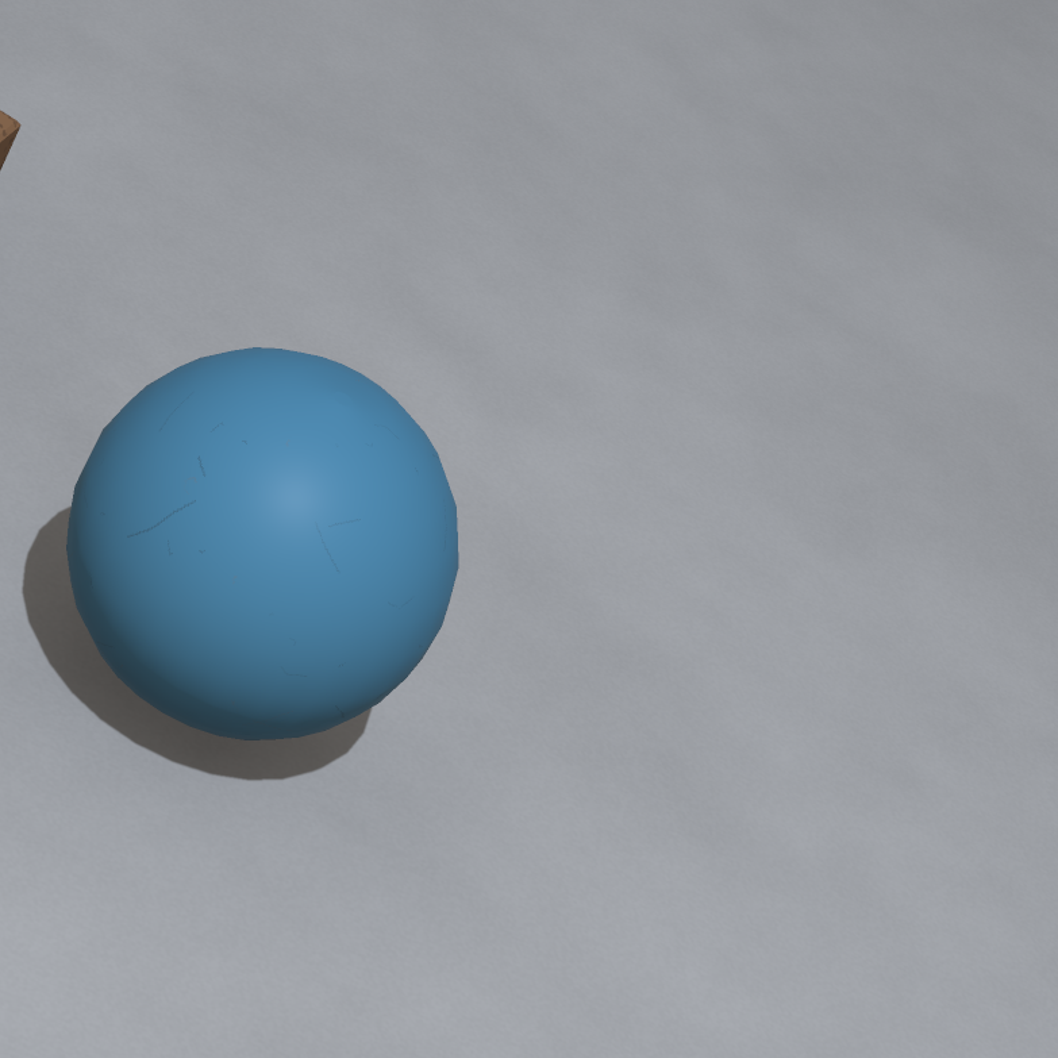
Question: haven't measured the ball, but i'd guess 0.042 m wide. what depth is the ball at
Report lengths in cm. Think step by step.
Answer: Real size ≈ 5.5 cm
Endpoints: (88, 630), (438, 456)
Size in pixels = √((438 − 88)² + (630 − 456)²) = 391 px
Focal length ≈ 3600 px
Depth = focal length × real size ÷ size in pixels = 3600 × 5.5 ÷ 391 = 50.6 cm
